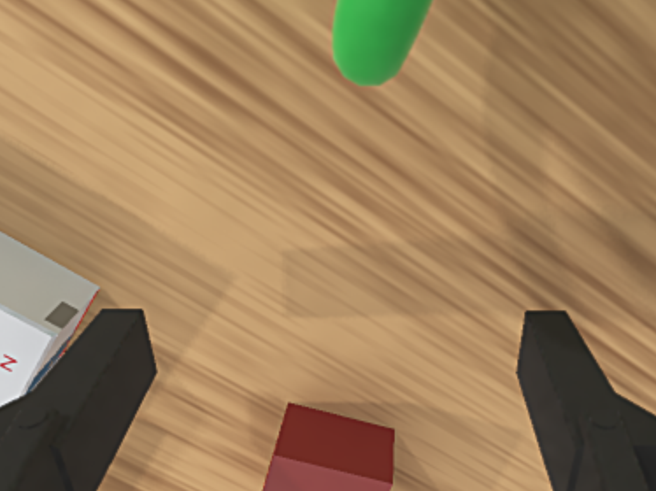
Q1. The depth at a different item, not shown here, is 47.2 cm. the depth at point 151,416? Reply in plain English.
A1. Somewhere near 18.8 cm.

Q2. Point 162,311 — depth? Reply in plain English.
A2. Somewhere near 17.1 cm.

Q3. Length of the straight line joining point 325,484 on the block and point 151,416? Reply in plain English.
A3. That's roughly 6 cm.

